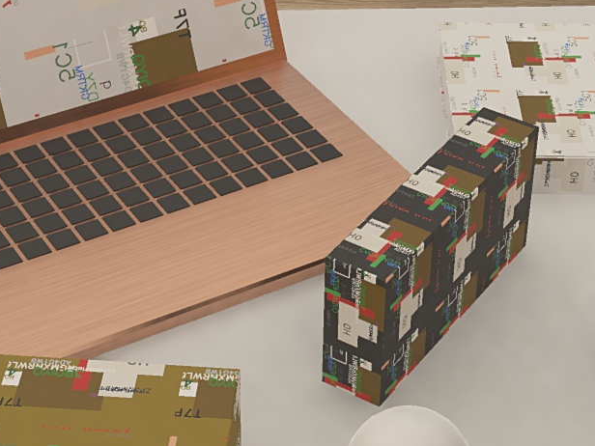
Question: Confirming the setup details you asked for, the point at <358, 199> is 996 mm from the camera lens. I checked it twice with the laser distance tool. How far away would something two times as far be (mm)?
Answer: It works out to 1992 mm.

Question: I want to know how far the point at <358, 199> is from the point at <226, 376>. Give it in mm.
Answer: It comes to 223 mm.

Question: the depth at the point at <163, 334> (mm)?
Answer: 916 mm from the camera.

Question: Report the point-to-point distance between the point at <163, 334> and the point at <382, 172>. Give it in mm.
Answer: 181 mm

